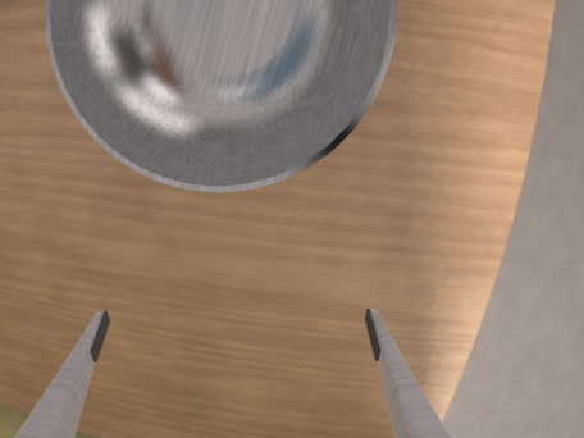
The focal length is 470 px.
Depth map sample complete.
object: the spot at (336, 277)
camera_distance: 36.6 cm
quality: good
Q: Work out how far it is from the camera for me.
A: 36.6 cm
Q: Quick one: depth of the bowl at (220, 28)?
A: 29.1 cm
